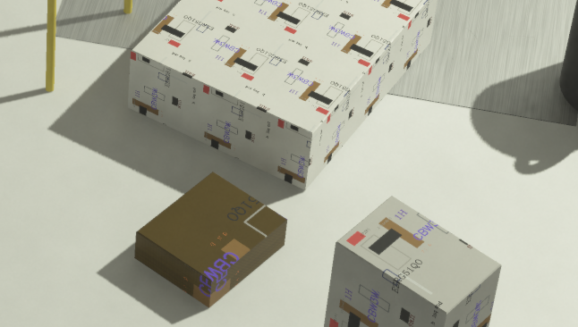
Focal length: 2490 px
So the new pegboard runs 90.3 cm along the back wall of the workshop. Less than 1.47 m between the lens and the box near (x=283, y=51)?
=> No
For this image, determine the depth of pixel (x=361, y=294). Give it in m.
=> 1.7 m
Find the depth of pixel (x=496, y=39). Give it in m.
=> 2.08 m
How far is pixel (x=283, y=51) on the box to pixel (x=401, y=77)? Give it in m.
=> 0.13 m
